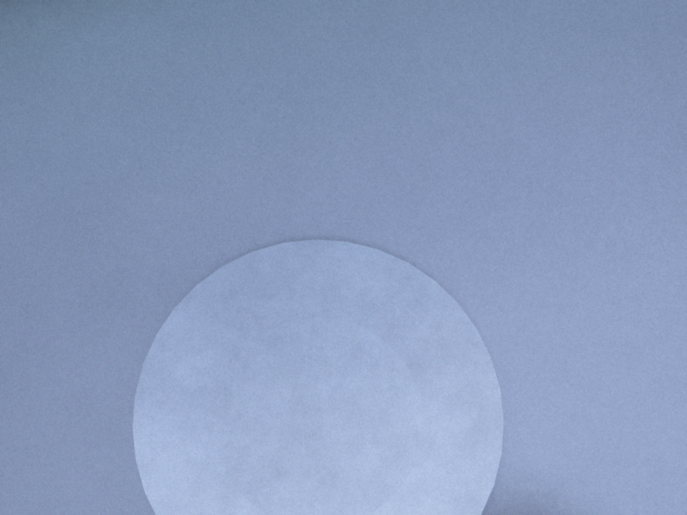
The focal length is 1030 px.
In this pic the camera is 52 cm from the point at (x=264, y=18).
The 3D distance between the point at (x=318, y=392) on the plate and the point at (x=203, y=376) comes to 6 cm.
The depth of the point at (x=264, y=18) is 52 cm.
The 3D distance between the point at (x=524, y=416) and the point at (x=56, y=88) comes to 29 cm.
